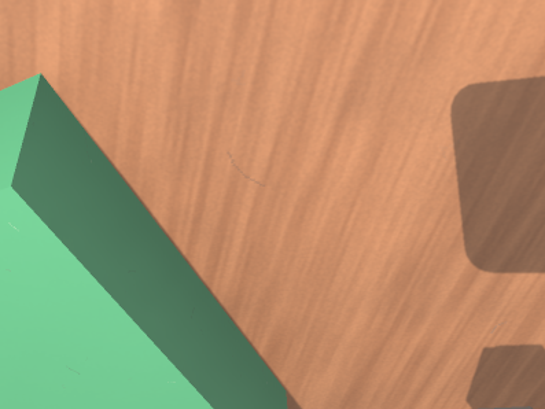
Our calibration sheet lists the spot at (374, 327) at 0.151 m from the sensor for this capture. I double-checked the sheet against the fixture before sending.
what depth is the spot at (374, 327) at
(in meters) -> 0.151 m
